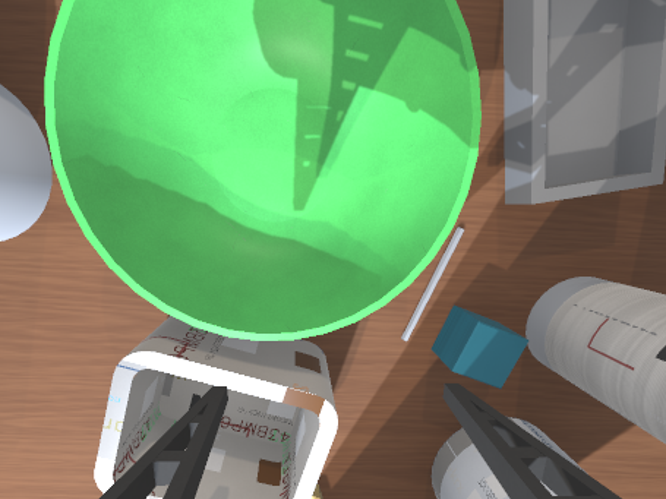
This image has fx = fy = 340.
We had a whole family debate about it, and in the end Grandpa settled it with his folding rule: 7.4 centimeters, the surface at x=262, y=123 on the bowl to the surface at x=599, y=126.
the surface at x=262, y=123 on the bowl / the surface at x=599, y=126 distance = 7.4 centimeters
